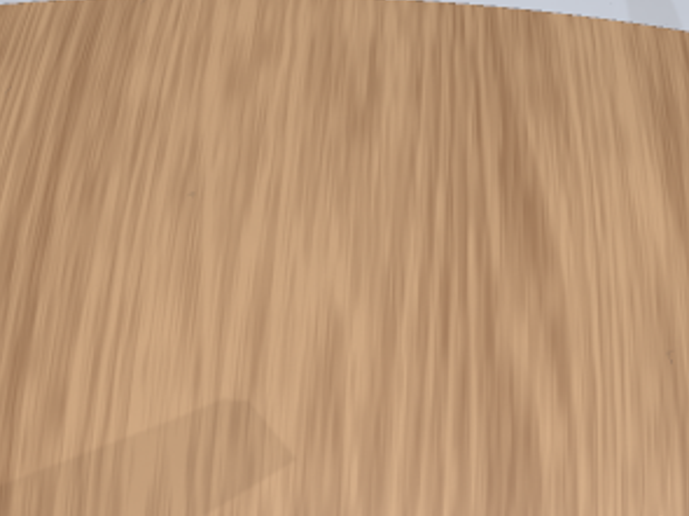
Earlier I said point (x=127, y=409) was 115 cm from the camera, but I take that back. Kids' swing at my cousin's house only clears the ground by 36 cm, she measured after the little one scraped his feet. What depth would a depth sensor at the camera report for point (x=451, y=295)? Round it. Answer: 19 cm.
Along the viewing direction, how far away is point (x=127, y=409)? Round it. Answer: 18 cm.
